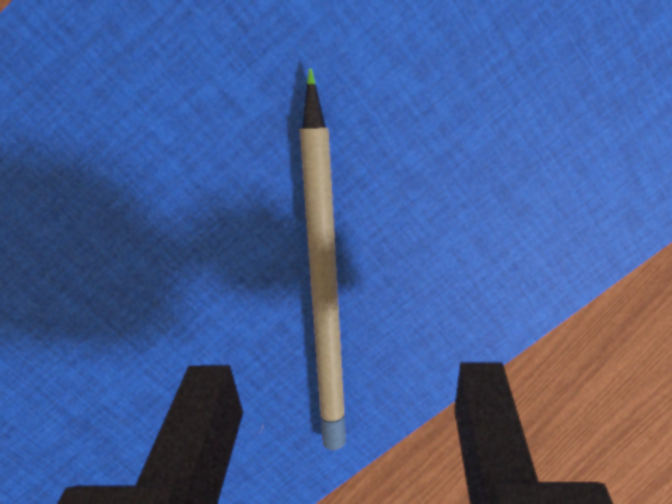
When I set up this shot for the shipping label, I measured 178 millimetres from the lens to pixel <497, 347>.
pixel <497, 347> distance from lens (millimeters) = 178
